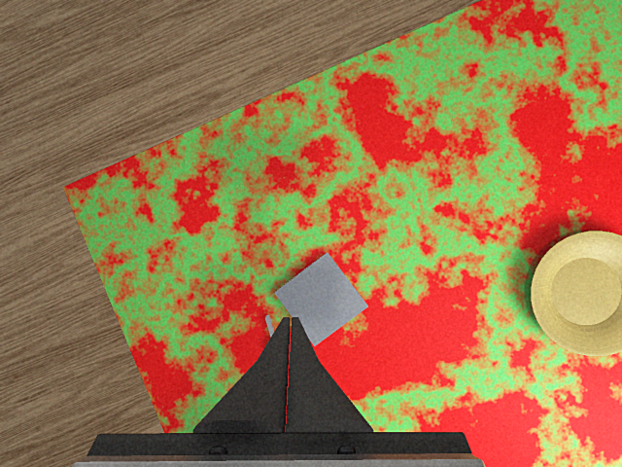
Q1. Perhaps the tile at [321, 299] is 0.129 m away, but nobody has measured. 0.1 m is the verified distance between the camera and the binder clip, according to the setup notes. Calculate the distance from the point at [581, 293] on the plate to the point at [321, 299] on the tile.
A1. Looks like 0.303 m.

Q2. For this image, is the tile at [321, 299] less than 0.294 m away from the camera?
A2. no

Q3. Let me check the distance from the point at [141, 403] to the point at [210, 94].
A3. About 1.059 m apart.

